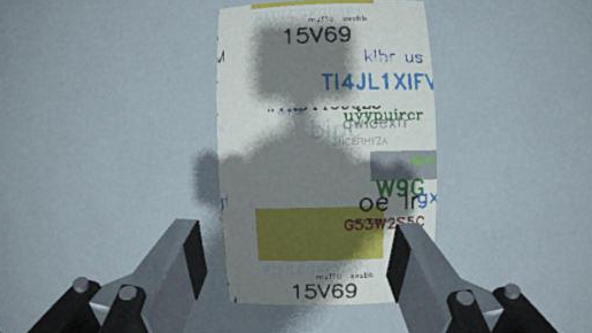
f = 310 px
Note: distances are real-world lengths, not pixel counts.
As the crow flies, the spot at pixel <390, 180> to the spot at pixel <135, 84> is 20.4 cm.
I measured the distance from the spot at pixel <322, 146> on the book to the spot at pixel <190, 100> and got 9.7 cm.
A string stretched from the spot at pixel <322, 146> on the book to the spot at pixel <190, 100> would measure 9.7 cm.
